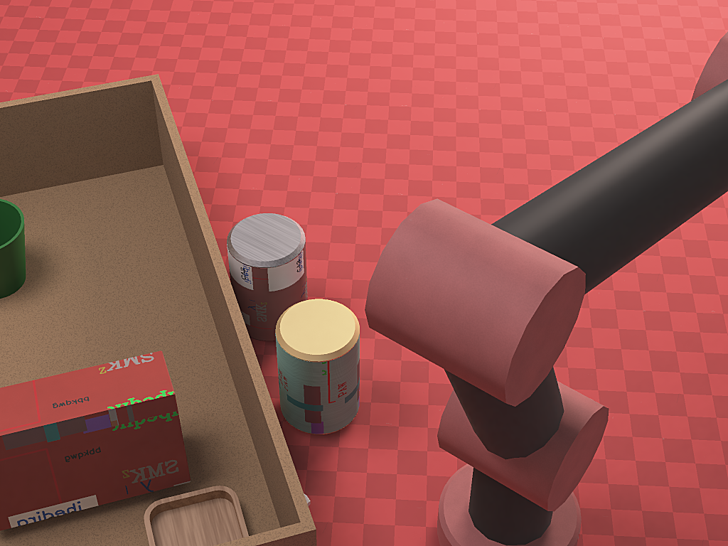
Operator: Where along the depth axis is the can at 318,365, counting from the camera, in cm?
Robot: approx. 105.8 cm
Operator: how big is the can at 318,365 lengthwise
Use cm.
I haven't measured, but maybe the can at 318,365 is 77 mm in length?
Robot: approx. 12.5 cm
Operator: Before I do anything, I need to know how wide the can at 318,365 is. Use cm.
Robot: approx. 7.2 cm
